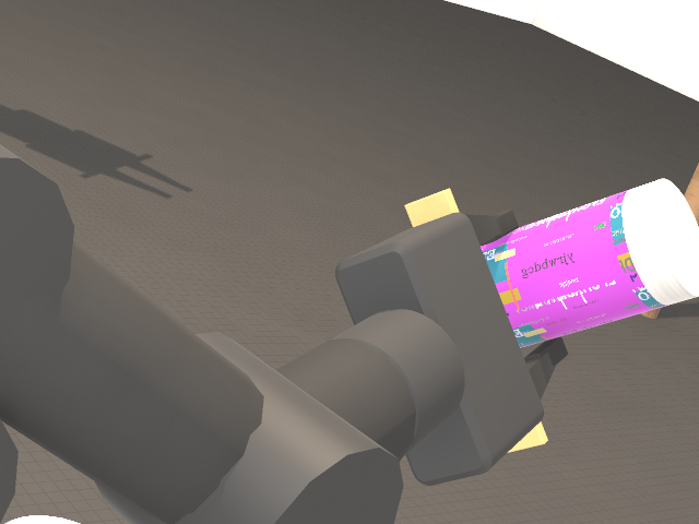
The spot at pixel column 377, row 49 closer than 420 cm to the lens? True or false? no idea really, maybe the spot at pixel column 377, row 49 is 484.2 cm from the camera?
True.

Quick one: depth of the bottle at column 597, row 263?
58 cm.

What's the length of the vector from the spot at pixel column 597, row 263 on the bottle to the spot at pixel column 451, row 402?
approx 12.4 cm

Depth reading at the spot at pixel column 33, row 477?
Maybe 71.5 cm.

